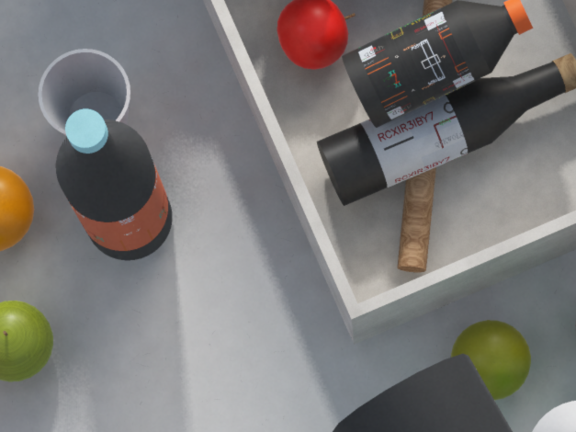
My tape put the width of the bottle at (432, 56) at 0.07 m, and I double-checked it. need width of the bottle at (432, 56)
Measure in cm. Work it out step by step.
True size = 7.0 cm, as given
There's nothing to calculate: the width is 7.0 cm.
